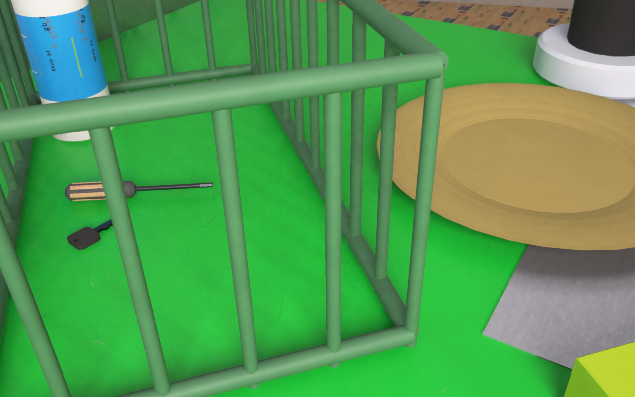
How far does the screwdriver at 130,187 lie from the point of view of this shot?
47.4 cm
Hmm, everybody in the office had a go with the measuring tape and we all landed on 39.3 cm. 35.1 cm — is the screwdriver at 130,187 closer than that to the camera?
no
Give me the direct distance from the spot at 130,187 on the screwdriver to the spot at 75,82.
10.6 cm
